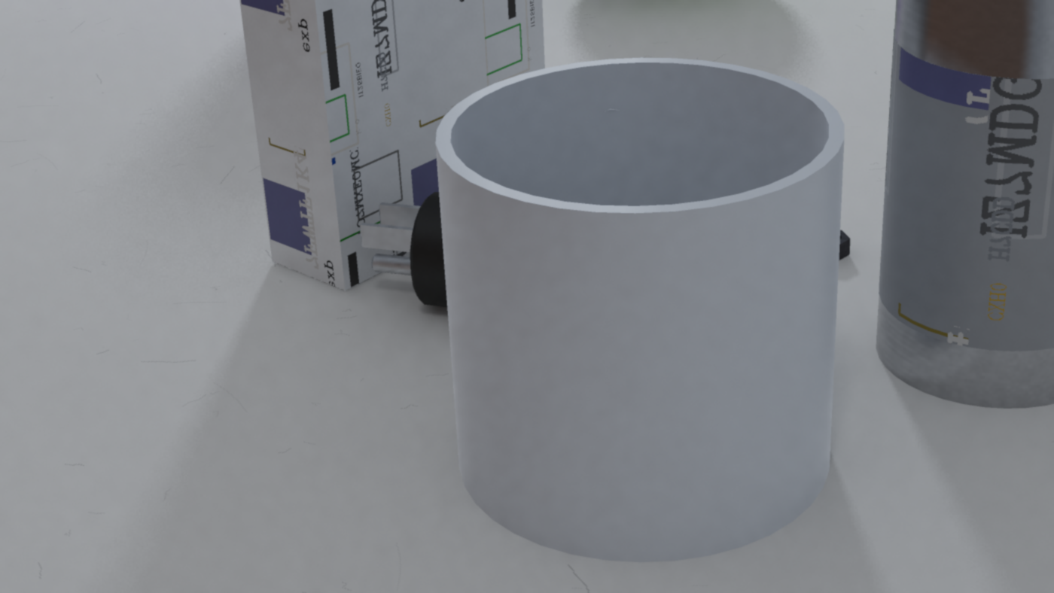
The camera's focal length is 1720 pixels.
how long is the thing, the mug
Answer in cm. 11.1 cm
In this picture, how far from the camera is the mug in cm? 32 cm
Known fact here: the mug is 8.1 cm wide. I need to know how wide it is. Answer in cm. 8.1 cm
